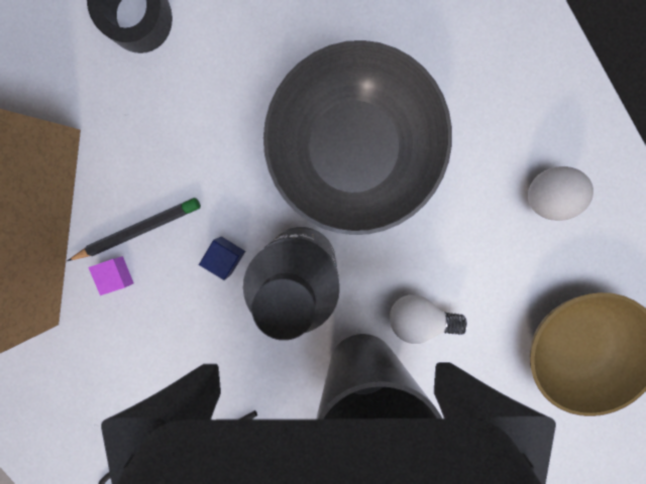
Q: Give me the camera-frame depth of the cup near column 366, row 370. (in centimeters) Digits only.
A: 21.2
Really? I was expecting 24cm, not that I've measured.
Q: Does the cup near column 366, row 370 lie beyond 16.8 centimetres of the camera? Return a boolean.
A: True
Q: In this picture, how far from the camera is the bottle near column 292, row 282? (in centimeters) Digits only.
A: 16
